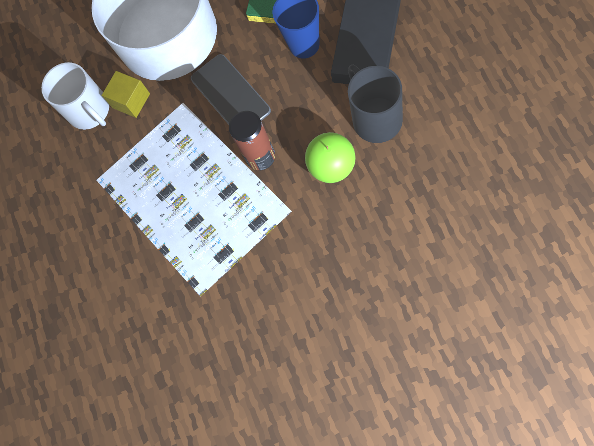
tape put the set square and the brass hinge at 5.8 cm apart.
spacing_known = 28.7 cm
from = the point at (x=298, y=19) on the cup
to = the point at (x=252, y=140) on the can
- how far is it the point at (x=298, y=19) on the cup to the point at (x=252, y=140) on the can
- 28.7 cm
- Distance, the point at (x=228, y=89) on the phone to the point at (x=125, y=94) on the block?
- about 18.1 cm
